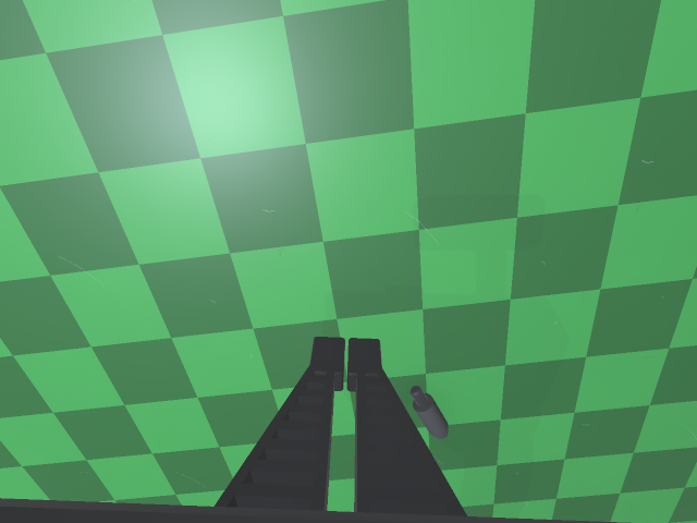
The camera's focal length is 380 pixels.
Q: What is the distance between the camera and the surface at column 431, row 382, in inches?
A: About 10.3 in.
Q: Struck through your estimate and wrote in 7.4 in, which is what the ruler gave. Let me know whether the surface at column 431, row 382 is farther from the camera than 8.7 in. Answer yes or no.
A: No.
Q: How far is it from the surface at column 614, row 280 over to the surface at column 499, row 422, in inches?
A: About 3.7 in.
